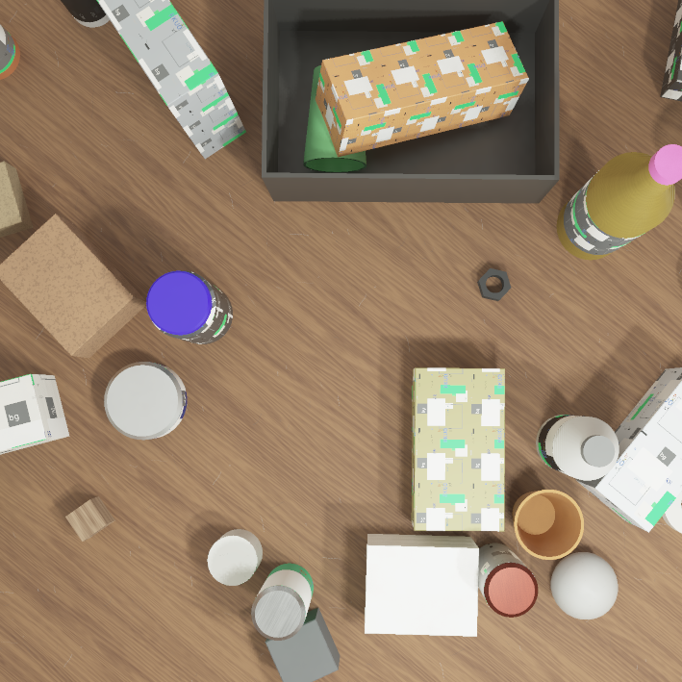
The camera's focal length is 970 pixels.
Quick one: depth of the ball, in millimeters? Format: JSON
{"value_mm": 1002}
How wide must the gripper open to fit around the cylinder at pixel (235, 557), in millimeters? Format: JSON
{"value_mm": 51}
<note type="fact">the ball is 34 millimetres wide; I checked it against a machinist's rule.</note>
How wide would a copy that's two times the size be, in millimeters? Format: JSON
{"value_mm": 68}
